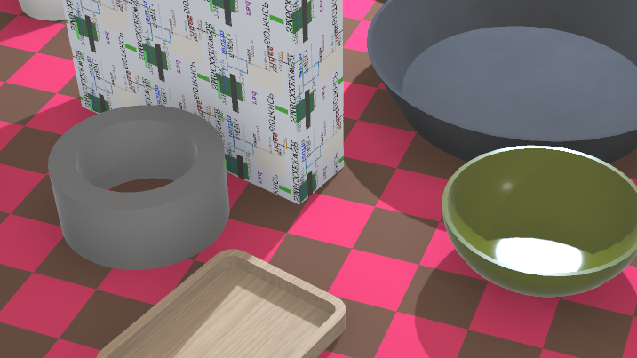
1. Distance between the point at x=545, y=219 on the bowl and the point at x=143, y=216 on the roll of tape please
Around 255 millimeters.
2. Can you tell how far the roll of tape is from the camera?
Around 690 millimeters.
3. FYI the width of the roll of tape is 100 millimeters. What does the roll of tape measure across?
100 millimeters.
